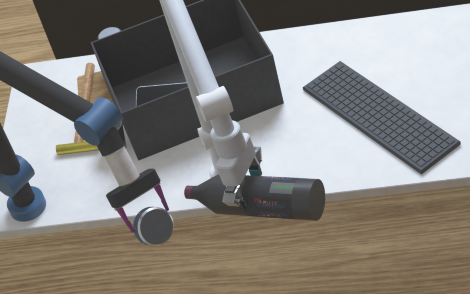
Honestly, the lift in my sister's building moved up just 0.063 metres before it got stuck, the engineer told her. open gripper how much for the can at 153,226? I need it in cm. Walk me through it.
Distance ≈ 263.1 cm
Opposite edges: (133, 223), (173, 229)
Apparent size = √((173 − 133)² + (229 − 223)²) = 40 px
Focal length ≈ 1220 px
Physical size = distance × apparent size / focal length = 263.1 × 40 / 1220 = 8.6 cm
